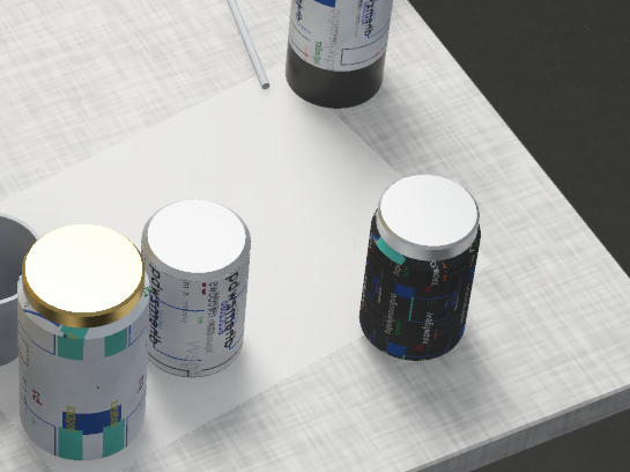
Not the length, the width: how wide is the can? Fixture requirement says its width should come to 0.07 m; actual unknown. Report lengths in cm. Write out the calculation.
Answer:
Depth: about 175.7 cm
Edge pixels: (150, 288), (246, 288)
Apparent size = 246 - 150 = 96 px
Focal length: about 2610 px
Physical size = depth * apparent size / focal length = 175.7 * 96 / 2610 = 6.5 cm
